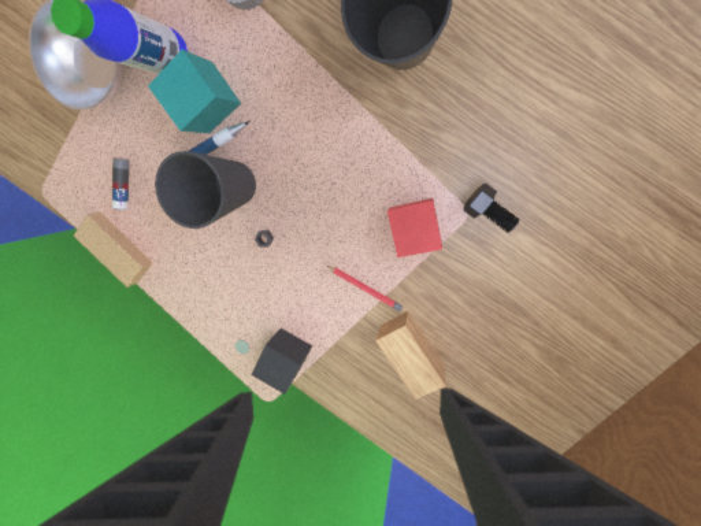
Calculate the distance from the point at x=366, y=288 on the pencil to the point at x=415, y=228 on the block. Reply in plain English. Measured point to point, the point at x=366, y=288 on the pencil and the point at x=415, y=228 on the block are 100 mm apart.
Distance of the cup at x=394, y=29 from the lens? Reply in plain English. The z-distance from the camera to the cup at x=394, y=29 is 387 mm.
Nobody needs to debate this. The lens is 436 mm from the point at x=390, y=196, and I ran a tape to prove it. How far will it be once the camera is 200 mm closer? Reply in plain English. That comes to 236 mm.
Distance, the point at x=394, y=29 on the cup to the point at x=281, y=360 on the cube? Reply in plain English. The straight-line distance between the point at x=394, y=29 on the cup and the point at x=281, y=360 on the cube is 388 mm.
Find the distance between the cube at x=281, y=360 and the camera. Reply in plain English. The distance between the lens and the cube at x=281, y=360 is 469 mm.
